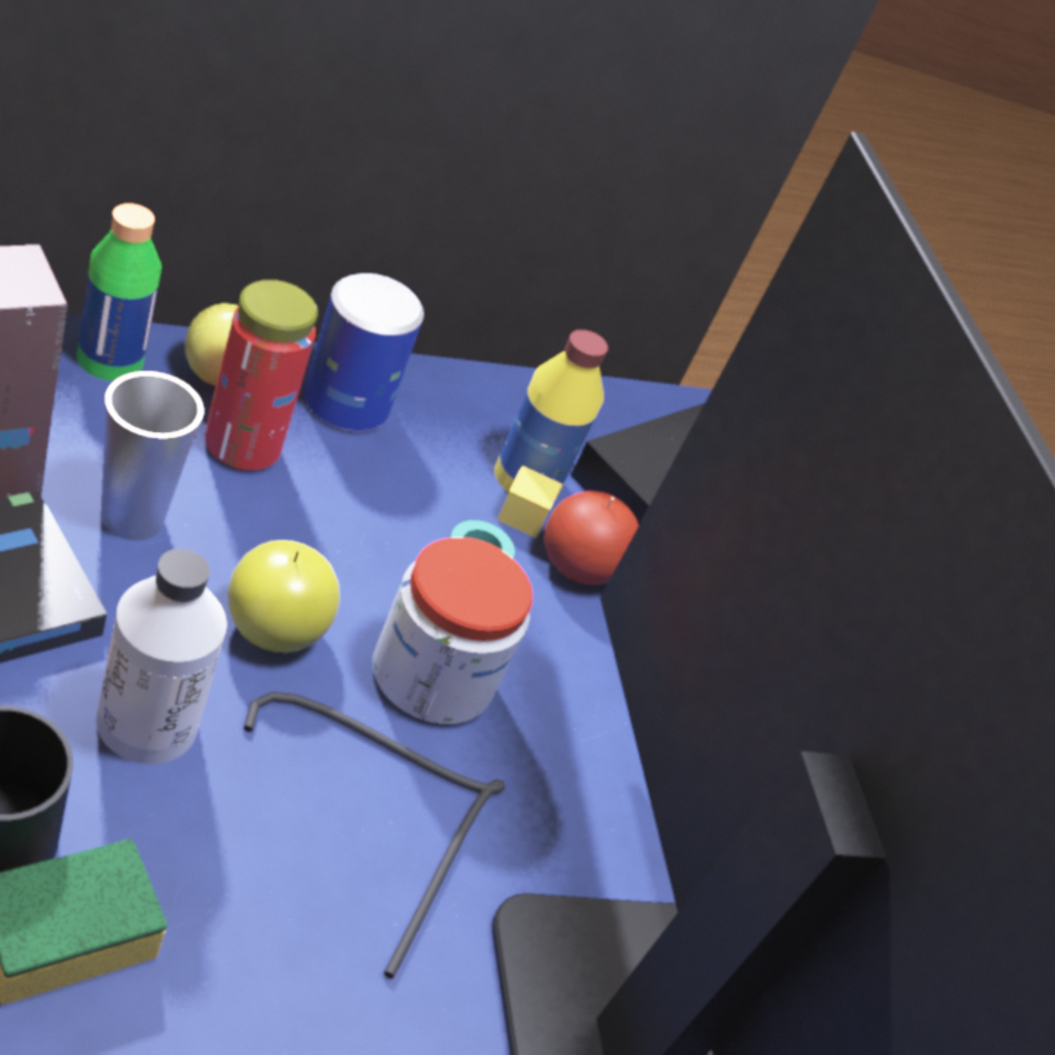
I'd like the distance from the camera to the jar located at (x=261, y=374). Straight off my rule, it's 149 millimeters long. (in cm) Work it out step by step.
Actual span ≈ 14.9 cm (given)
Edges: (233, 467), (285, 284)
Span in pixels = √((285 − 233)² + (467 − 284)²) = 190 px
Focal length ≈ 1470 px
Depth = focal length × actual span ÷ span in pixels = 1470 × 14.9 ÷ 190 = 115.3 cm
